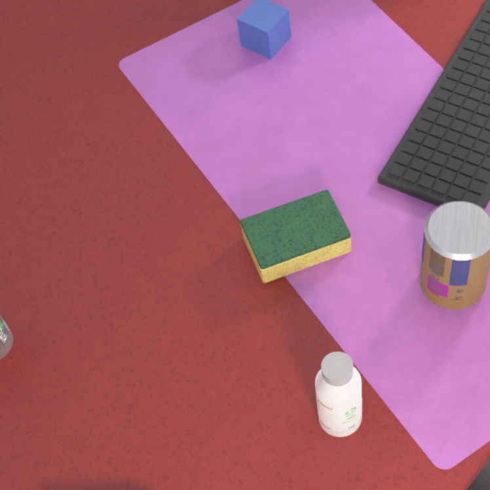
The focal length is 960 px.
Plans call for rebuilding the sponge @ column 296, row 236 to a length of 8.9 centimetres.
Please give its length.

approx. 11.2 centimetres

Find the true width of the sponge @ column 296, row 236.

approx. 7.7 centimetres

